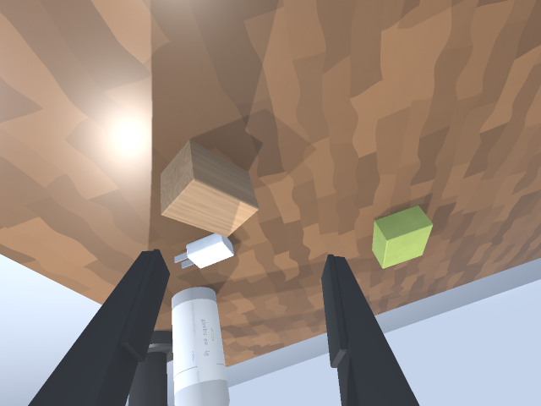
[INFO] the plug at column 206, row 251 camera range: 27 centimeters.
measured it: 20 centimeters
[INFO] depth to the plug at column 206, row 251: 20 centimeters.
